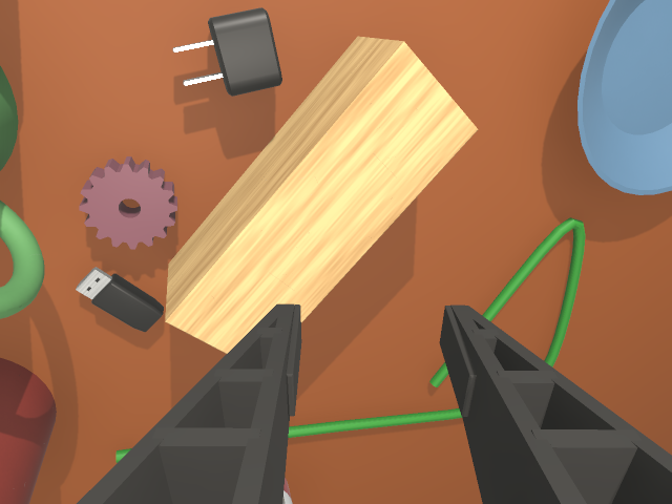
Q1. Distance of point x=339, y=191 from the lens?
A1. About 18.7 centimeters.

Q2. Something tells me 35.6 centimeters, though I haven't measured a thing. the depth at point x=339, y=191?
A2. 18.7 centimeters.

